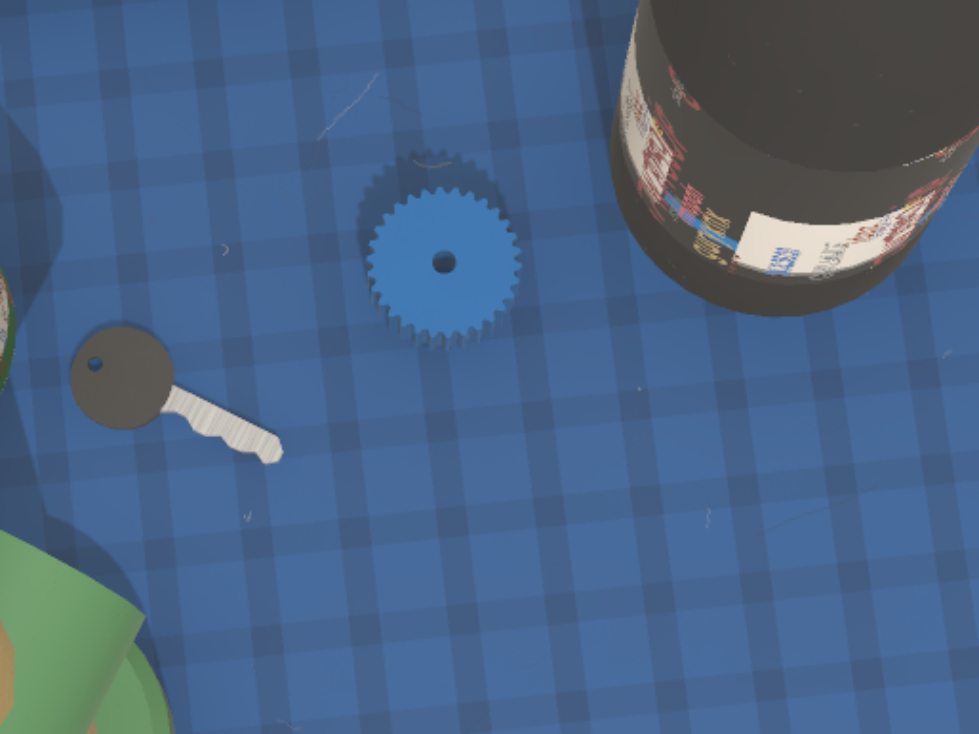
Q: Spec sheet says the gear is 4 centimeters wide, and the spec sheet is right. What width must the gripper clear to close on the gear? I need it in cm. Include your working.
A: Physical size ≈ 4.0 cm (given)
So the width is 4.0 cm.
